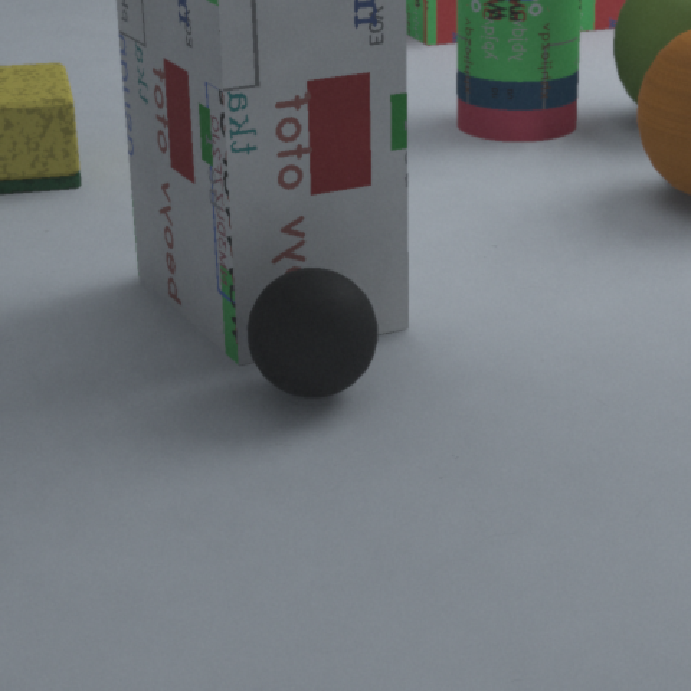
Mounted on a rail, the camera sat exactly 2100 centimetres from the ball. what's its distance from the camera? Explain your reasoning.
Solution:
2100 centimetres can't be right, so I'll go by the picture.
Real size ≈ 3.9 cm
Edge pixels: (248, 333), (377, 333)
Size in the image = 377 - 248 = 129 px
Focal length ≈ 1610 px
Depth = focal length * real size / size in the image = 1610 * 3.9 / 129 = 48.7 cm
